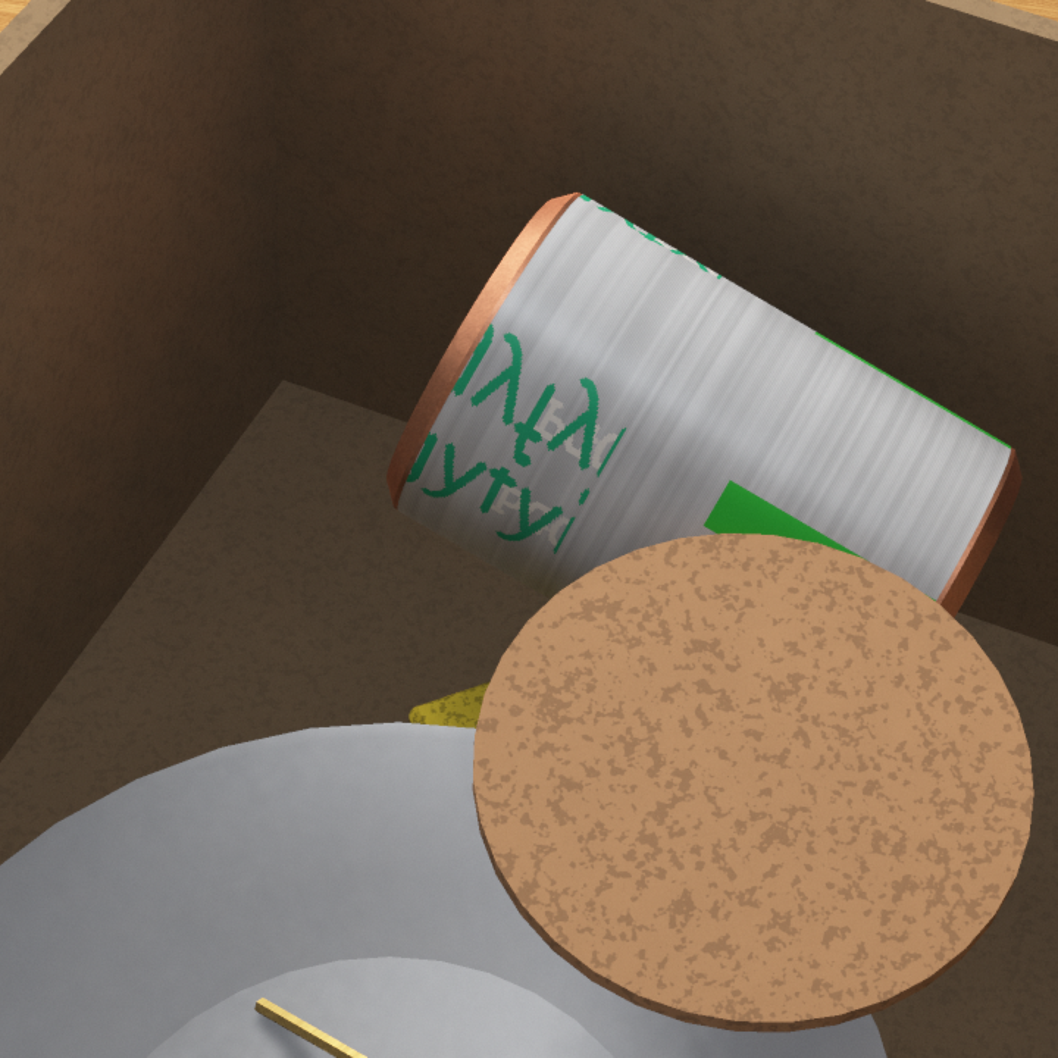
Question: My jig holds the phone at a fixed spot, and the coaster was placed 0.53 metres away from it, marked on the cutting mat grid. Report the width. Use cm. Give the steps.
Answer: Distance from the camera: about 53.0 cm (your figure)
Edges: (473, 783), (1032, 783)
Size in the image = 1032 - 473 = 559 px
Focal length: about 2970 px
Real size = distance from the camera * size in the image / focal length = 53.0 * 559 / 2970 = 10.0 cm
